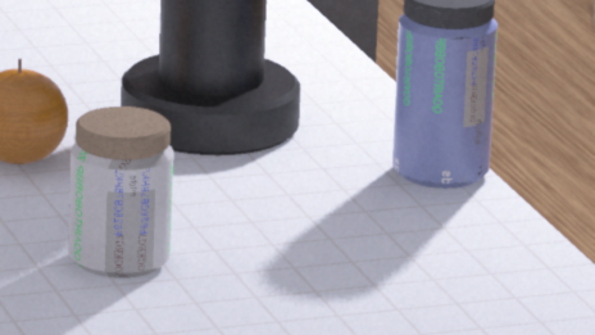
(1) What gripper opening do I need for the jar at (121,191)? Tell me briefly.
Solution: The jar at (121,191) measures 0.06m across.
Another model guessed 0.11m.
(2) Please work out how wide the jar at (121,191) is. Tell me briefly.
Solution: In reality, the jar at (121,191) is 0.06m wide.
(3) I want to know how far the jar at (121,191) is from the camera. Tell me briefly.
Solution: The distance from the camera to the jar at (121,191) is 2.73m.
